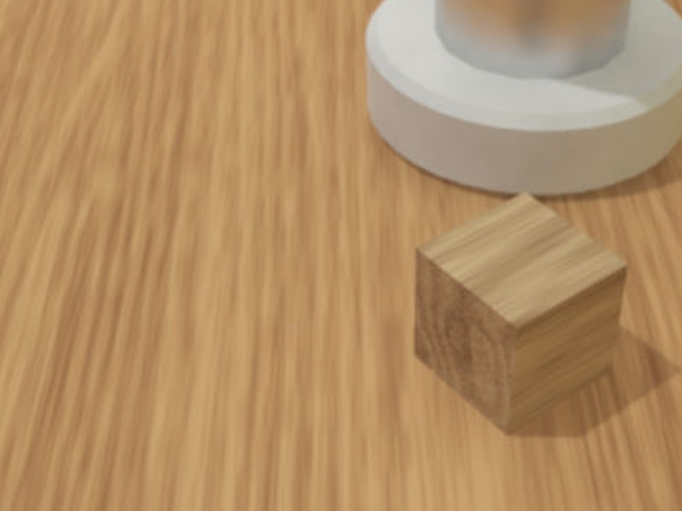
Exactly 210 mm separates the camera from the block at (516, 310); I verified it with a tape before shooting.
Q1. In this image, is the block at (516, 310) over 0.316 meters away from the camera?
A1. no

